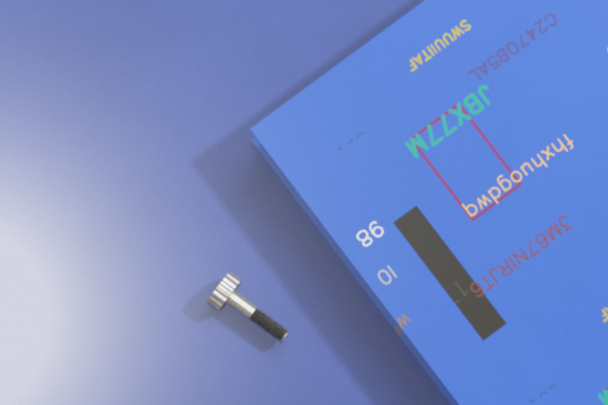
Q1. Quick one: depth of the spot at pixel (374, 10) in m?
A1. 0.851

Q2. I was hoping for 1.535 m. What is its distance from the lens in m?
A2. 0.851

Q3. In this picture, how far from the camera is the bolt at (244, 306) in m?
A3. 0.833

